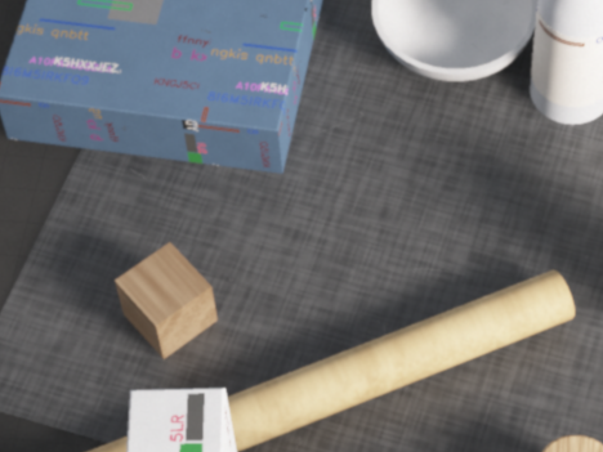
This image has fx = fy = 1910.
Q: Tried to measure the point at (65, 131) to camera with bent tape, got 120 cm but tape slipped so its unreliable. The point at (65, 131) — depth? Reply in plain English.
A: 97.4 cm.
